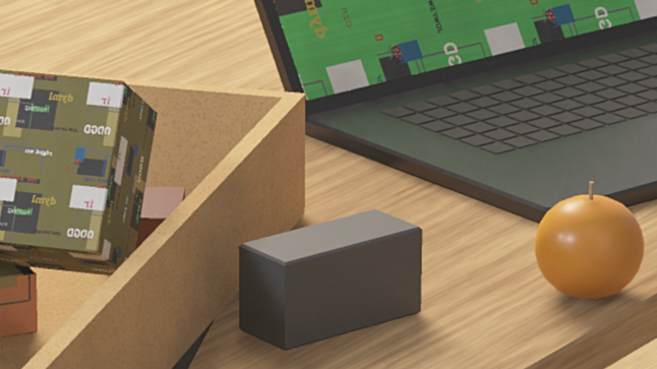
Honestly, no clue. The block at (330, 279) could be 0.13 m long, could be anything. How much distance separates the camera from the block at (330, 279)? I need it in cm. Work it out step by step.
Real span: about 10.6 cm
Edge pixels: (239, 303), (421, 256)
Span in pixels = sqrt((421 - 239)^2 + (303 - 256)^2) = 188 px
Focal length: about 3620 px
Depth = focal length * real span / span in pixels = 3620 * 10.6 / 188 = 204.1 cm
